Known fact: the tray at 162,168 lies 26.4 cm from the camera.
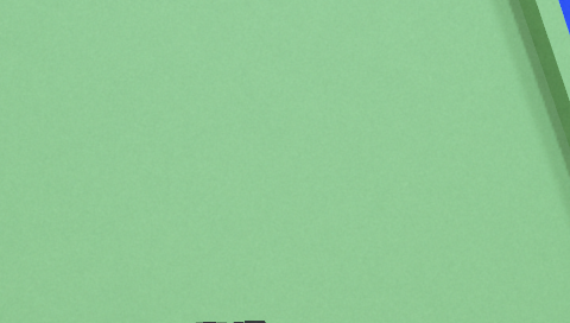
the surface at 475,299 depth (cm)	29.8
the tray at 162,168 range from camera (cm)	26.4
